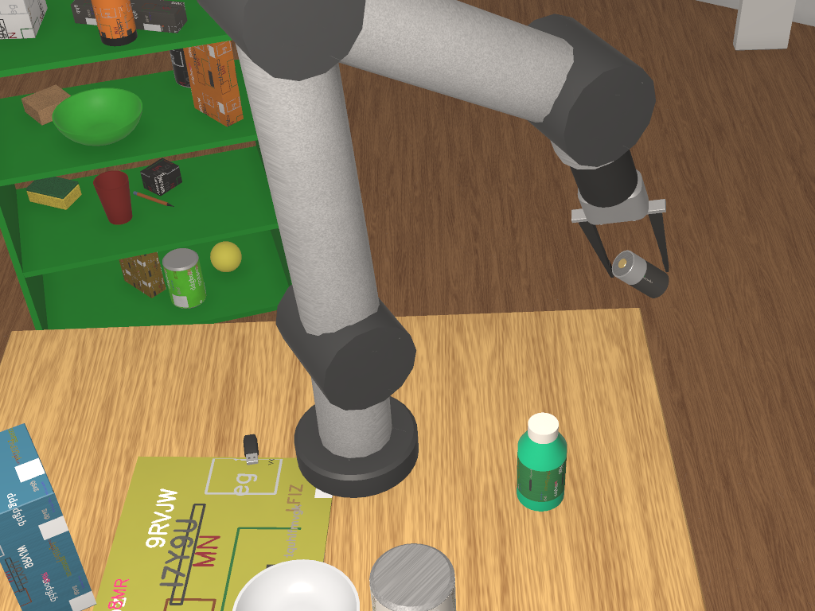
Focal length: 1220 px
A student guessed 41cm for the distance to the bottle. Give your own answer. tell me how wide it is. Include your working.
Distance from the camera ≈ 120.3 cm
Edges: (518, 461), (566, 462)
Size in pixels = √((566 - 518)² + (462 - 461)²) = 48 px
Actual size = distance from the camera · size in pixels / focal length = 120.3 · 48 / 1220 = 4.7 cm
